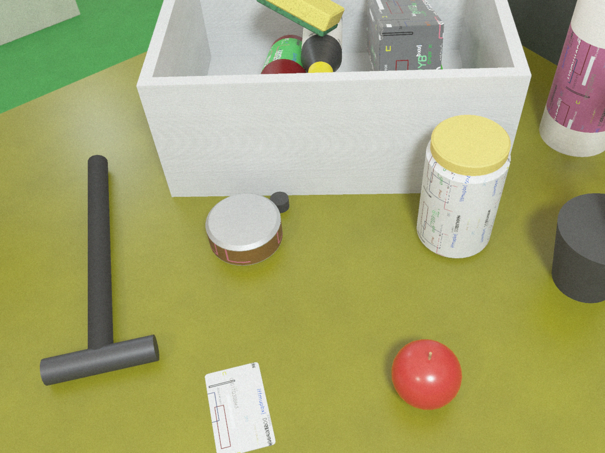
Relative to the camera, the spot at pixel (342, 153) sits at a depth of 72 centimetres.
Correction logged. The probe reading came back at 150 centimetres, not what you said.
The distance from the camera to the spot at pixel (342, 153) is 150 centimetres.
